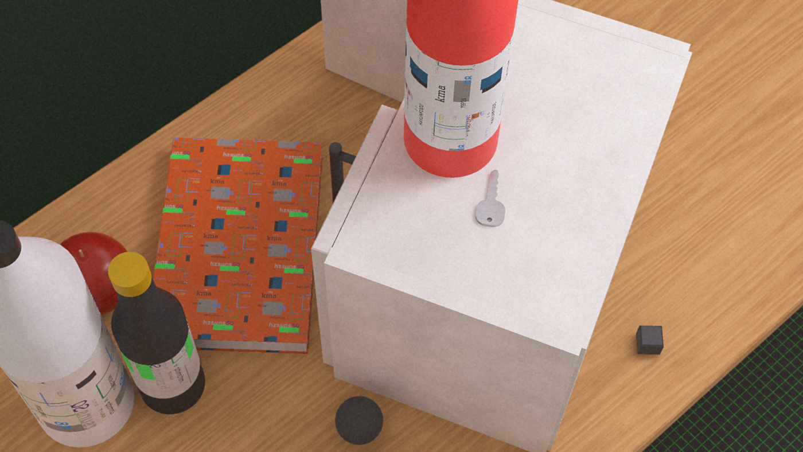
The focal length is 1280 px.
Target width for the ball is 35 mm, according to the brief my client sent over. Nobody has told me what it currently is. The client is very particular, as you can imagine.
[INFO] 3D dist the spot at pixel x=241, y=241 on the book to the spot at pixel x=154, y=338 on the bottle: 207 mm
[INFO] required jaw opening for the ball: 42 mm
